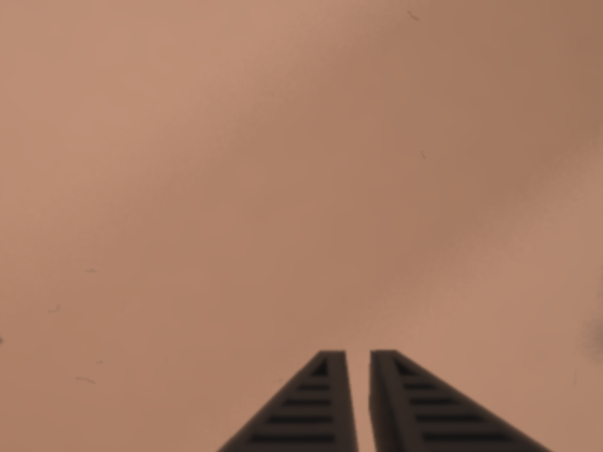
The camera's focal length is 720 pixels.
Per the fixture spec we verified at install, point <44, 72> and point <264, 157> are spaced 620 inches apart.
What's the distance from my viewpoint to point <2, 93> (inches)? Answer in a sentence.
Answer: The depth is 10.7 inches.
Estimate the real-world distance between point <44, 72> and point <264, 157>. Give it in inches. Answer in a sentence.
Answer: I think there's been a mix-up: it looks like 3.5 inches, not 620 inches.
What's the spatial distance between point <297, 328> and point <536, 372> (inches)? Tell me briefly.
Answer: Straight line: 4 inches.
